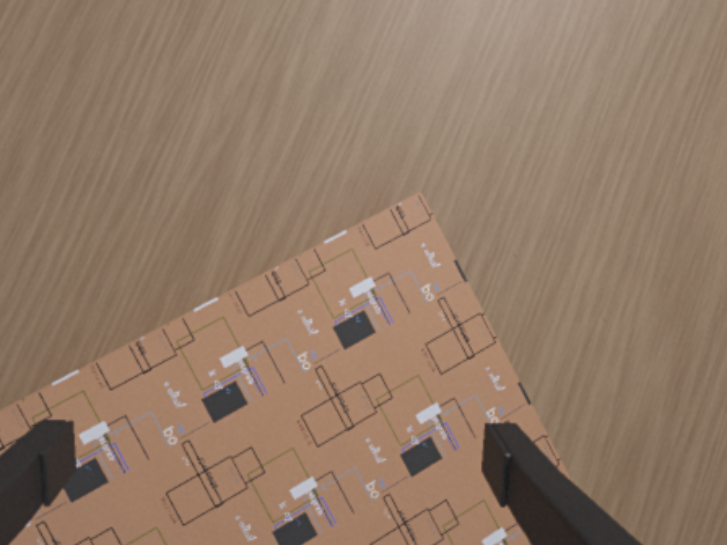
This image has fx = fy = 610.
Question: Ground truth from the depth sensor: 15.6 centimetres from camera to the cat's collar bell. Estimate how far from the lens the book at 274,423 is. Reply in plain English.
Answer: The camera is separated from the book at 274,423 by 23.7 centimetres.

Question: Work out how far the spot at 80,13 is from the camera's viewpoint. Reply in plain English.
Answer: The z-distance from the camera to the spot at 80,13 is 25.1 centimetres.

